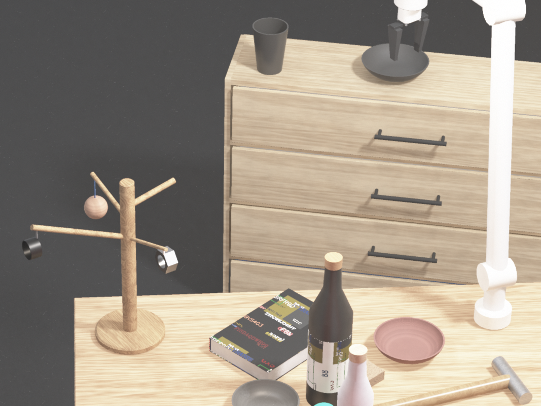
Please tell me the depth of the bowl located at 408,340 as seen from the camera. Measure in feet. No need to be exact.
12
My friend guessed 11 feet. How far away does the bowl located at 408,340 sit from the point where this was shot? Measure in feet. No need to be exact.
12
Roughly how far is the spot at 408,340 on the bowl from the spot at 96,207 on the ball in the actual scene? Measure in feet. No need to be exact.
2
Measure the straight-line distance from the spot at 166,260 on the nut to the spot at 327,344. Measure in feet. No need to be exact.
1
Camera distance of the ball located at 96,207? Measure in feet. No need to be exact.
12
